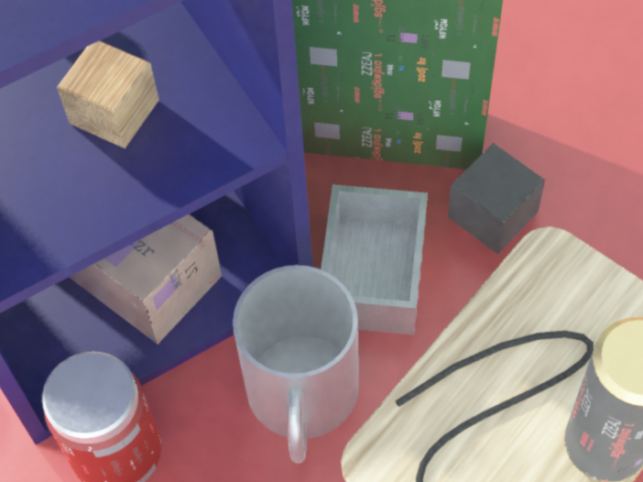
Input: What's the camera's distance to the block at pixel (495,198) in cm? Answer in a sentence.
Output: The camera is separated from the block at pixel (495,198) by 101.4 cm.
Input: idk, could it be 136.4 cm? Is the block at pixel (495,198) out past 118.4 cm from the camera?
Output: no
